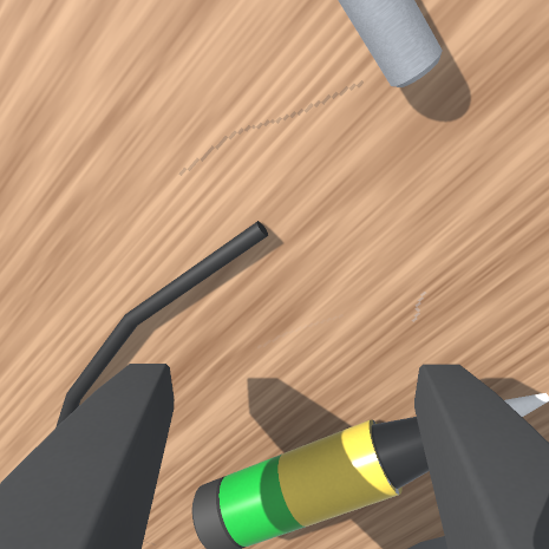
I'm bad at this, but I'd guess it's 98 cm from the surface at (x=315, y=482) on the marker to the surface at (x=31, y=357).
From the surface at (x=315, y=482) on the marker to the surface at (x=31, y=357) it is 7.4 cm.
